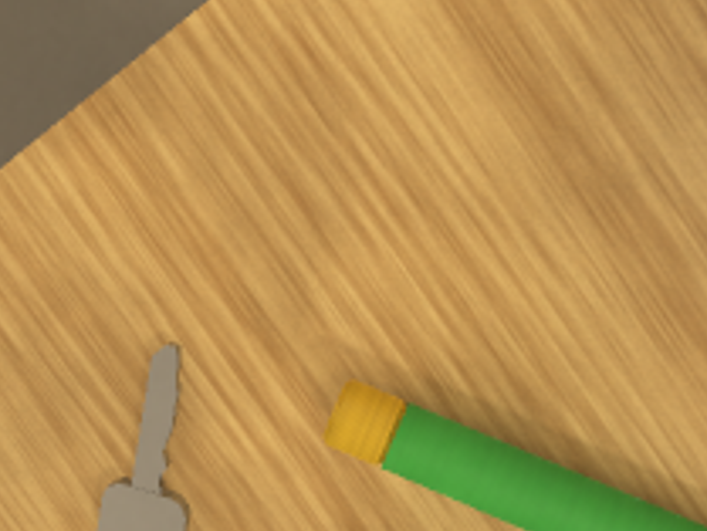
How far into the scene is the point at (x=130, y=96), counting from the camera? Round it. roughly 22cm
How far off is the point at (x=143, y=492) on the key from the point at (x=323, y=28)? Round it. roughly 10cm
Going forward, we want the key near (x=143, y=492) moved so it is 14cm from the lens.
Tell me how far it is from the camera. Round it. roughly 23cm
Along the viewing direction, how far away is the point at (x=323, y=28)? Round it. roughly 21cm
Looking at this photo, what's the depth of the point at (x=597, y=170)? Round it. roughly 20cm
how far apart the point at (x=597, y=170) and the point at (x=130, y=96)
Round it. roughly 8cm
